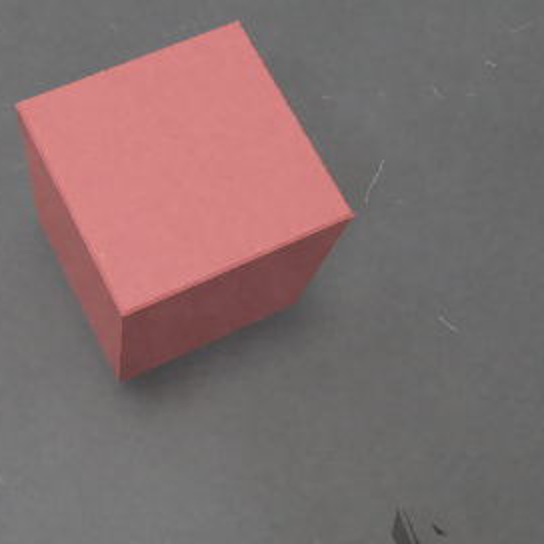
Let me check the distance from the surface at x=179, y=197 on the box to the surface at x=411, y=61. Approximately 0.144 m.
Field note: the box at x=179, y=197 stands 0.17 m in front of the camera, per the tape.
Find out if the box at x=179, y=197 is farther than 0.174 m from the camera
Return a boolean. False
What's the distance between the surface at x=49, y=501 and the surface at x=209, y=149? Approximately 0.104 m.
